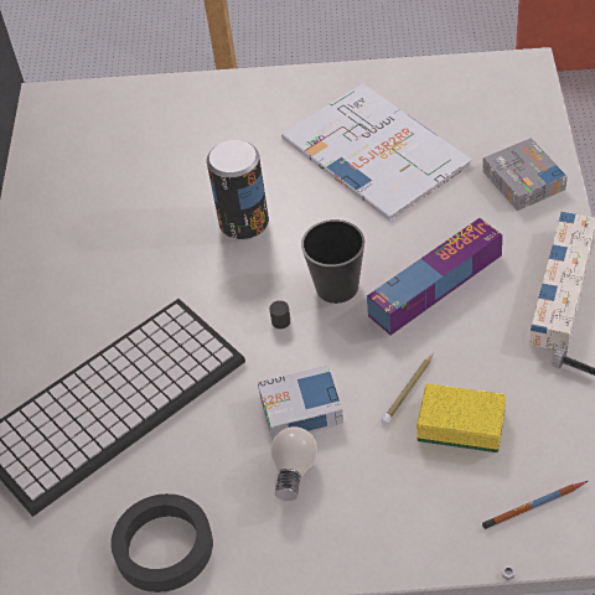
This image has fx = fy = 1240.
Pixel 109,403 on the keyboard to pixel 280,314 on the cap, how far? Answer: Approximately 0.23 meters.
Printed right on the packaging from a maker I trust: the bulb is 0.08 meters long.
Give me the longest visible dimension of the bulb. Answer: 0.08 meters.
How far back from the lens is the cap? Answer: Approximately 1.52 meters.
